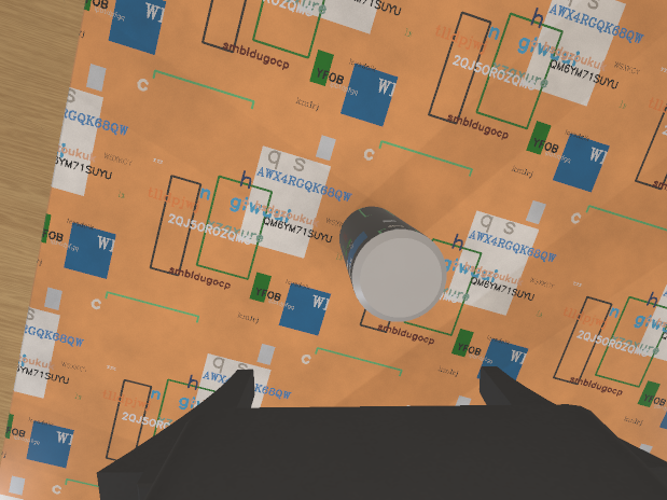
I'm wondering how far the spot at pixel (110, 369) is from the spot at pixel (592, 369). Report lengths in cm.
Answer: approximately 42.9cm
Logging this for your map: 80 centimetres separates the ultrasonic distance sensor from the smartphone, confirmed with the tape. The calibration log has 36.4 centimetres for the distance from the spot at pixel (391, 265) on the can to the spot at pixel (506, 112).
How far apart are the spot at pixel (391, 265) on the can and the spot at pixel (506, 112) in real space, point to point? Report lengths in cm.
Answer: 36.4cm
